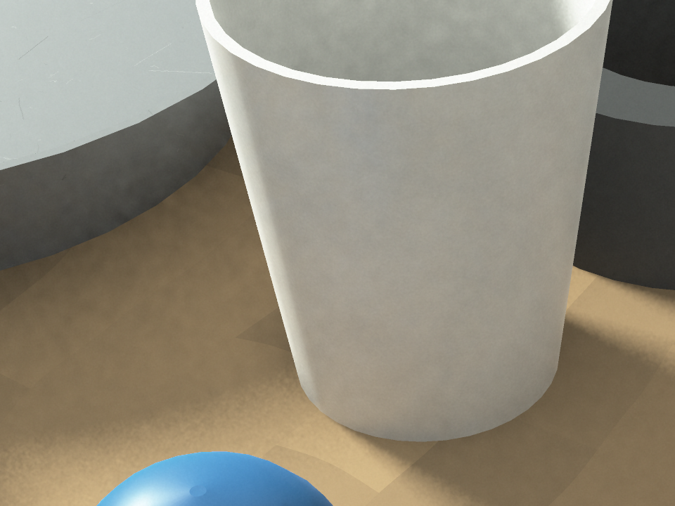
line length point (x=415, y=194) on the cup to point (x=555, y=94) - 36 millimetres.
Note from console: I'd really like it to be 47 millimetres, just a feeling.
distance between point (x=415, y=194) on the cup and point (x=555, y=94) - 36 millimetres.
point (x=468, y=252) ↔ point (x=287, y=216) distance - 40 millimetres.
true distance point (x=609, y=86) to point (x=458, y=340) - 88 millimetres.
